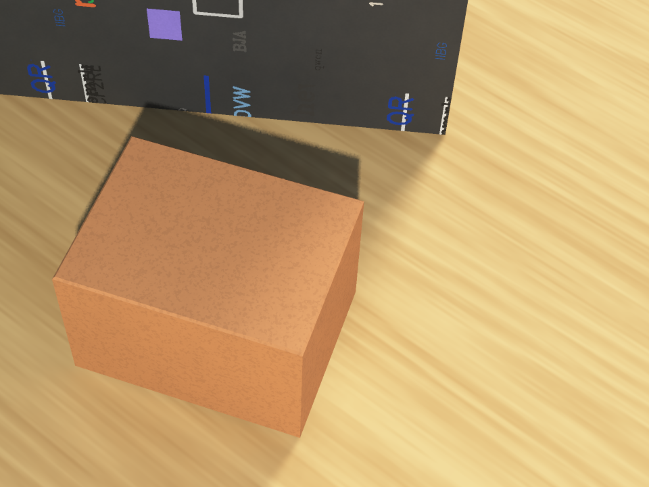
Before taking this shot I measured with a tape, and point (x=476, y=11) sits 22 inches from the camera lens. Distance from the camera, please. 22 inches
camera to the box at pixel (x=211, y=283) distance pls 15.8 inches
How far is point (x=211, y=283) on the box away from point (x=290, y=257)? 1.1 inches
